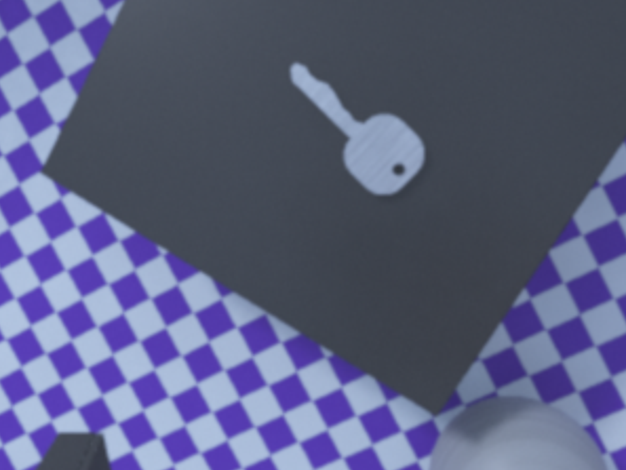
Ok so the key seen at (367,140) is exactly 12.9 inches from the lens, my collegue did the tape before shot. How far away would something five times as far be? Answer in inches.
64.5
